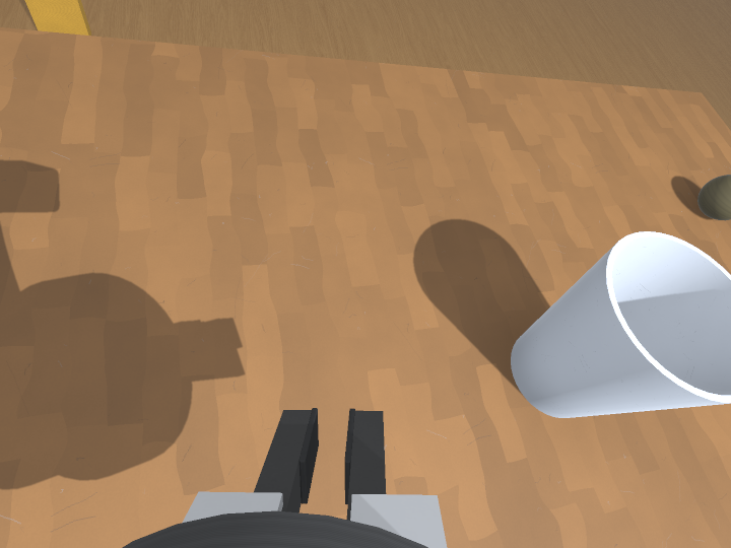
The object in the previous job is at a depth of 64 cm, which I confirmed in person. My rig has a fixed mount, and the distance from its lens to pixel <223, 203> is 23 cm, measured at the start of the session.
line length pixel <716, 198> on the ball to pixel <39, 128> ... 43 cm
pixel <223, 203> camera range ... 23 cm
